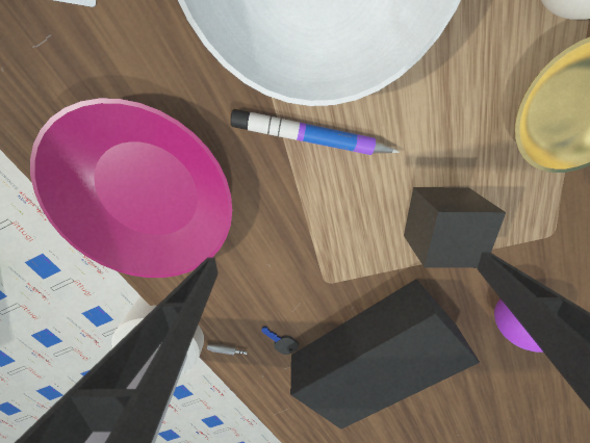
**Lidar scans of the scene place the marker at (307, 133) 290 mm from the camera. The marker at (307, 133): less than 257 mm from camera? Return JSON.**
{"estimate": false}

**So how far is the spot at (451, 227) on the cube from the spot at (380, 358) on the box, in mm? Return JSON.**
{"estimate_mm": 201}

